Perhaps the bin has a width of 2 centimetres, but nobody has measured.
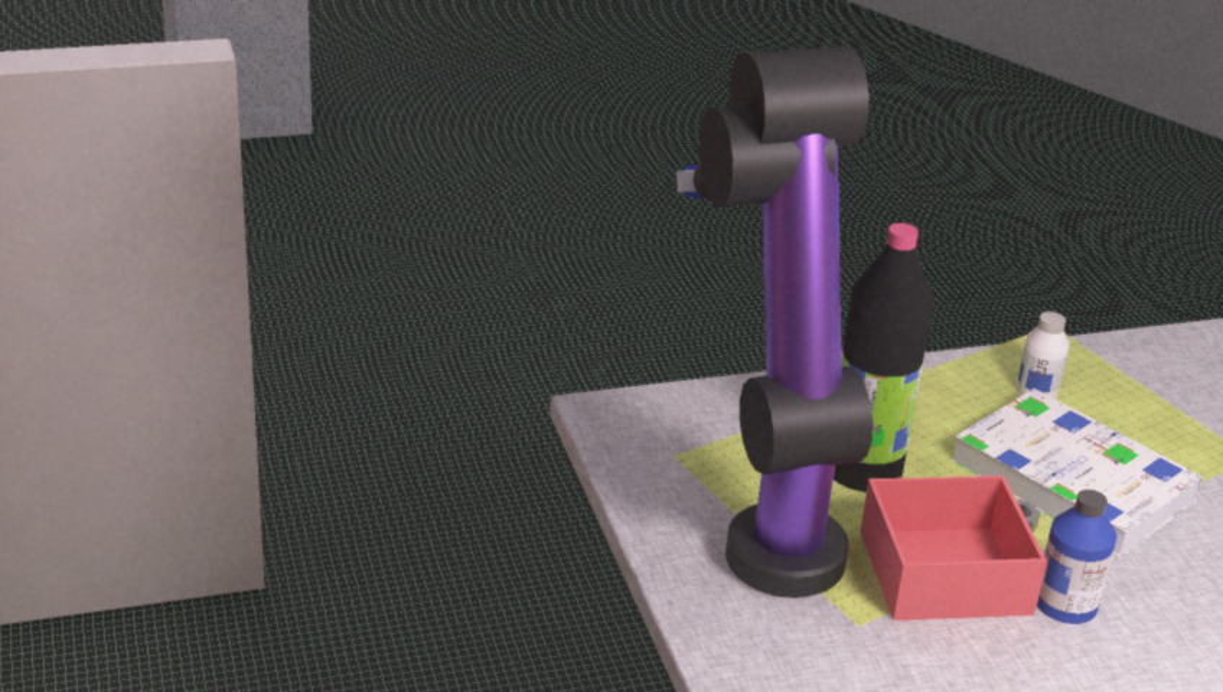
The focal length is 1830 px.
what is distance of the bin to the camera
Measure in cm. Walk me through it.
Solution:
Physical size ≈ 17.5 cm
Opposite edges: (868, 550), (1038, 544)
Apparent size = √((1038 − 868)² + (550 − 544)²) = 170 px
Depth = focal length × physical size / apparent size = 1830 × 17.5 / 170 = 188.4 cm
